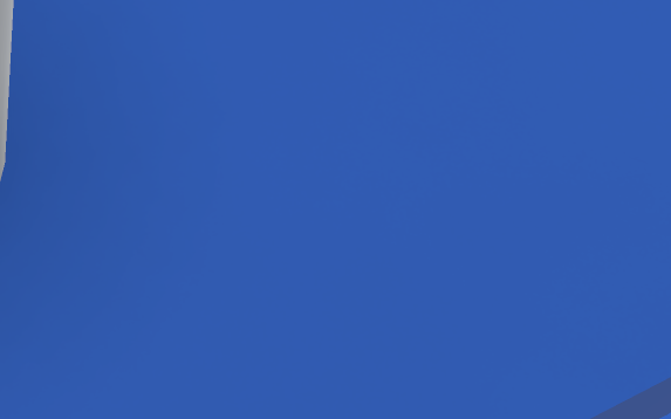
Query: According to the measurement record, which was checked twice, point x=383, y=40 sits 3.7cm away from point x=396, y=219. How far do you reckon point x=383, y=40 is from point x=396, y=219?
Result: 3.7cm.
